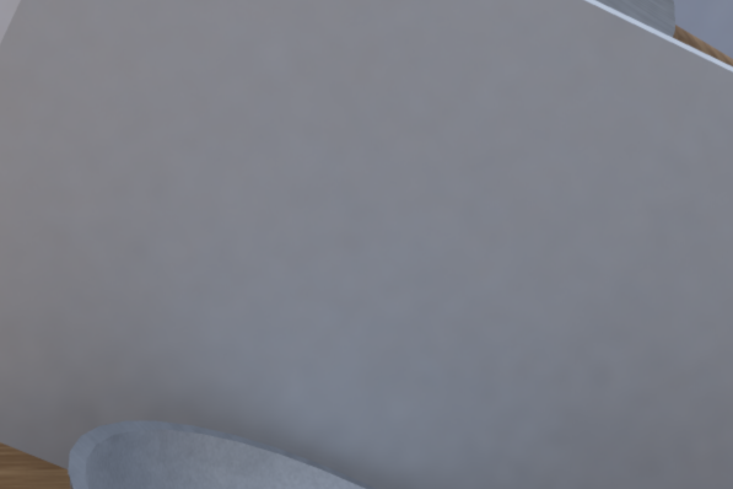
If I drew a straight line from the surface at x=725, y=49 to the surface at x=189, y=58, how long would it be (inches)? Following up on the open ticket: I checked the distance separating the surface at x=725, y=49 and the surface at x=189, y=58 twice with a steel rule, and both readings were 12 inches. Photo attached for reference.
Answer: It's 12 inches, as stated.
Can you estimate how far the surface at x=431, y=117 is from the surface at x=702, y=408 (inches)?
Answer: Straight line: 2.8 inches.
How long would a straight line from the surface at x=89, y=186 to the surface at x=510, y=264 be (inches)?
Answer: Straight line: 2.7 inches.
